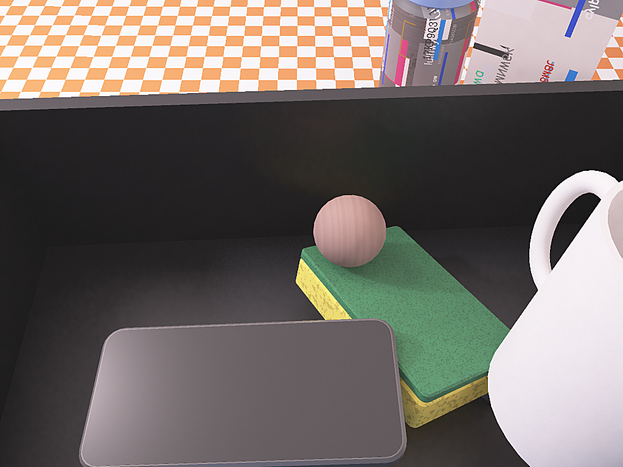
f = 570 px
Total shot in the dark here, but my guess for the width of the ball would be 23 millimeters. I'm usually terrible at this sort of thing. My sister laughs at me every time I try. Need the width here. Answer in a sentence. For the ball, the width is 39 millimeters.
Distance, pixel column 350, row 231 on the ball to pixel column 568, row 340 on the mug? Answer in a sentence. Between pixel column 350, row 231 on the ball and pixel column 568, row 340 on the mug, the distance is 120 millimeters.
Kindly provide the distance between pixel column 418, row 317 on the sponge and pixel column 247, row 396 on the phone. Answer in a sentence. In the real scene, pixel column 418, row 317 on the sponge and pixel column 247, row 396 on the phone are separated by 98 millimeters, point to point.
